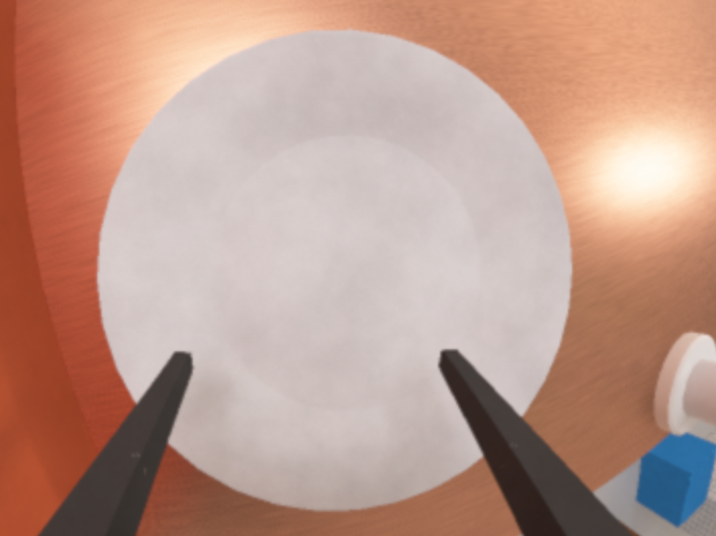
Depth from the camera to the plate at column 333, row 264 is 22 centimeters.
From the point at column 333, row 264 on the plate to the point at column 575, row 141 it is 20 centimeters.
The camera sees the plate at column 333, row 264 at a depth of 22 centimeters.
